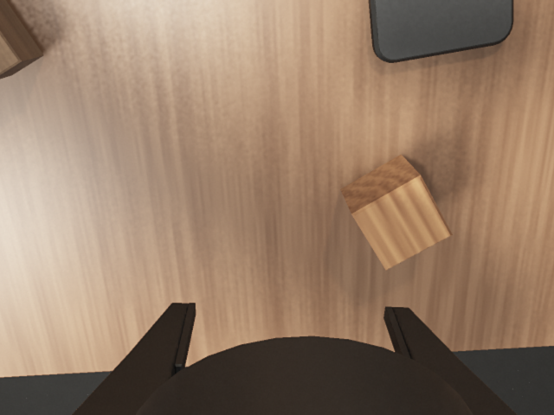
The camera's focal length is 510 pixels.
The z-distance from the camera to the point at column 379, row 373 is 9 cm.
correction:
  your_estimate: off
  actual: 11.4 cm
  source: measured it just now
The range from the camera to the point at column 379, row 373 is 11.4 cm.
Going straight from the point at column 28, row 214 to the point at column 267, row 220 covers 17.3 cm.
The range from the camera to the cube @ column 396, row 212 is 32.1 cm.
